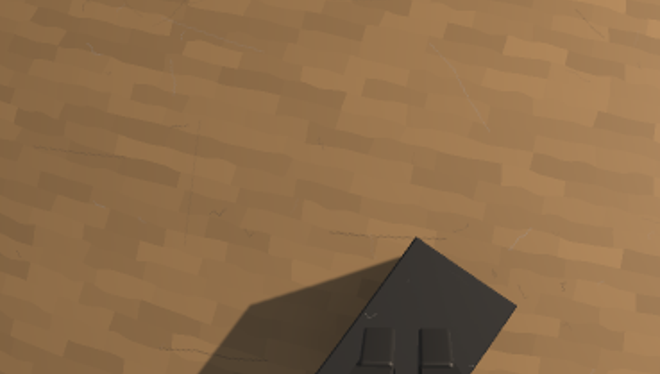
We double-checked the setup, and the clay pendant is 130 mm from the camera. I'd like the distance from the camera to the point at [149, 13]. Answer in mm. 345 mm.
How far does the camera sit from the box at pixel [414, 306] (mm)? 256 mm.
